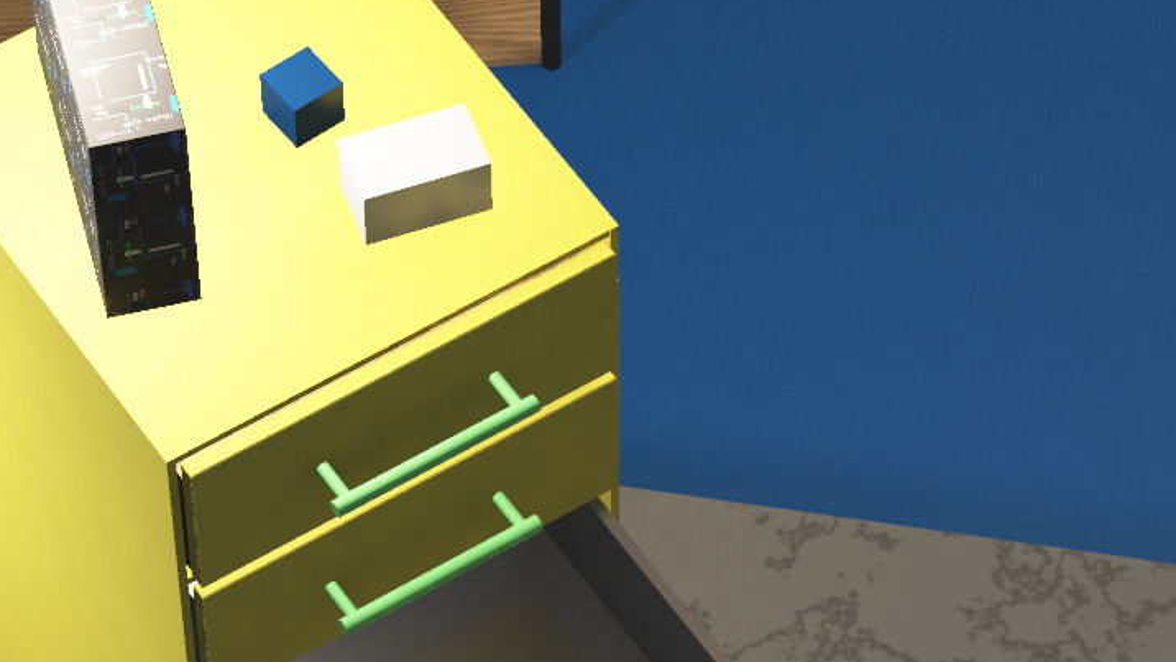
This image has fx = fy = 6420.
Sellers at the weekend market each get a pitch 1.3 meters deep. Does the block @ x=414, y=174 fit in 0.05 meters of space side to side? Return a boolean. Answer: False
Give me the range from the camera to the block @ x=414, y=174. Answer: 3.77 meters
